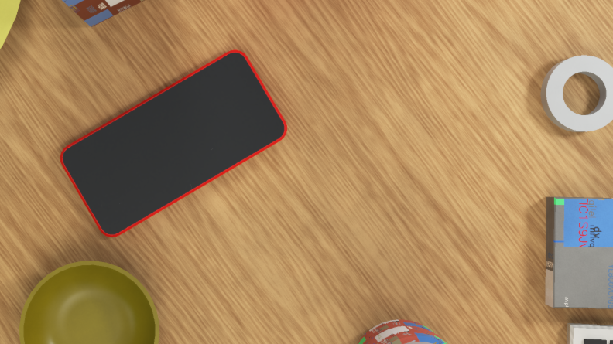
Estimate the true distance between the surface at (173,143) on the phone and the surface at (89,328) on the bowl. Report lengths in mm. 149 millimeters
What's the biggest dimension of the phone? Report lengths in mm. 157 millimeters
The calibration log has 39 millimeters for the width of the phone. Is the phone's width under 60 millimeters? yes
